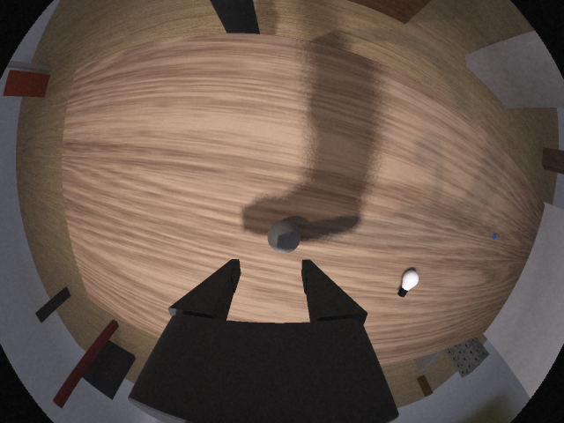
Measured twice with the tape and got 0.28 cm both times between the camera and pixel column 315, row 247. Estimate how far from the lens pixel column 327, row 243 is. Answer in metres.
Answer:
0.273 metres
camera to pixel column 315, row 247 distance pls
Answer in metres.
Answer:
0.28 cm can't be right. It looks like about 0.275 metres.
